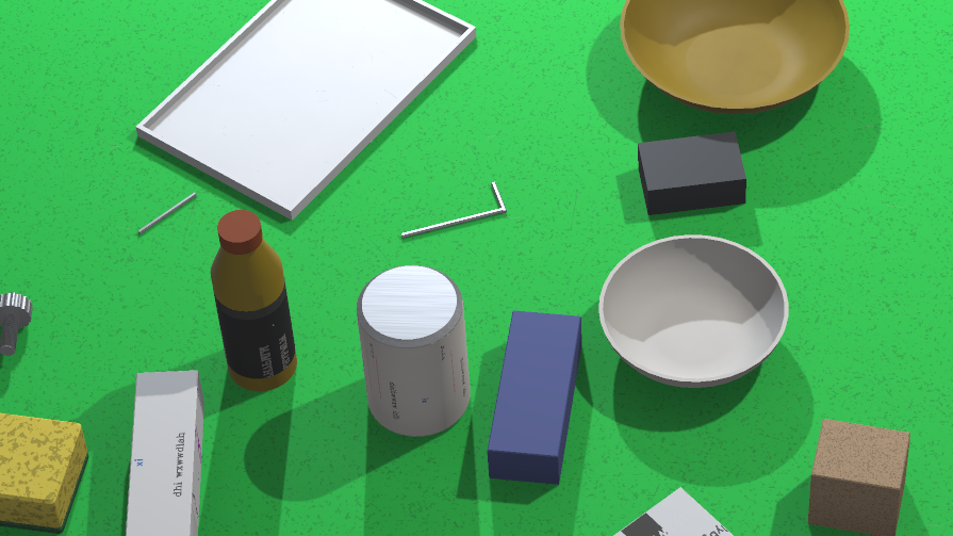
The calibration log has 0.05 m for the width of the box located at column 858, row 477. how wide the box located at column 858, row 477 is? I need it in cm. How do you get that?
Actual size ≈ 5.0 cm (your figure)
So the width is 5.0 cm.
